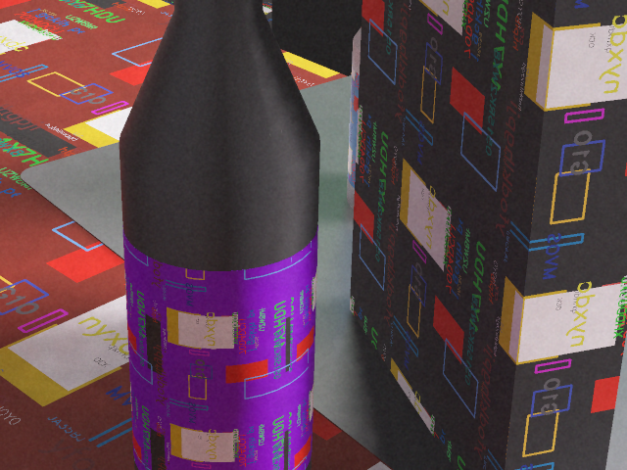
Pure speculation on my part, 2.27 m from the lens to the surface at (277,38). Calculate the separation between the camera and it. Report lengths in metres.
Around 2.7 m.
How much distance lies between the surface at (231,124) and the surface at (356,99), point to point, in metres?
Around 0.35 m.
